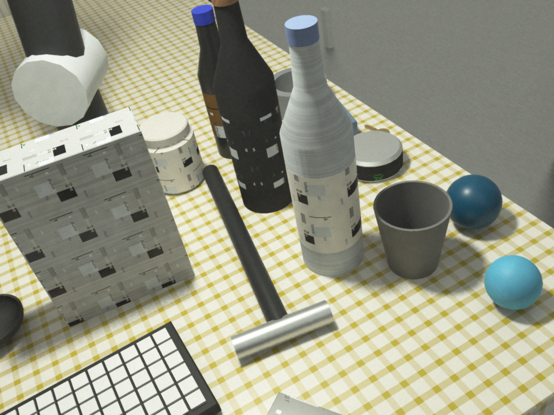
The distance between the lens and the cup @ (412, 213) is 26.6in.
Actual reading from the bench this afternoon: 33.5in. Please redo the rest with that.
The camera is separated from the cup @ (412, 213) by 33.5in.
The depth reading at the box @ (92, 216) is 30.5in.
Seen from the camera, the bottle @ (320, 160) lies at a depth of 28.3in.
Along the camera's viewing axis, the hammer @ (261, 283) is 32.7in out.
